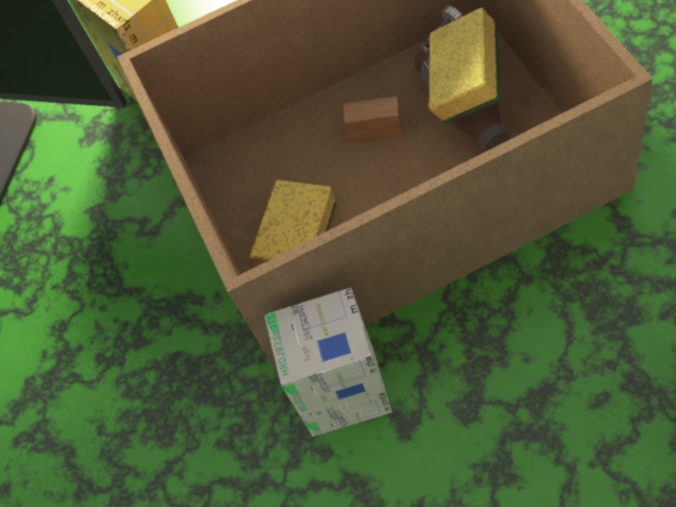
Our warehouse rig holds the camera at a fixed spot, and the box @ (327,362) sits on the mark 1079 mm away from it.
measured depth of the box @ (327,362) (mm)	1079
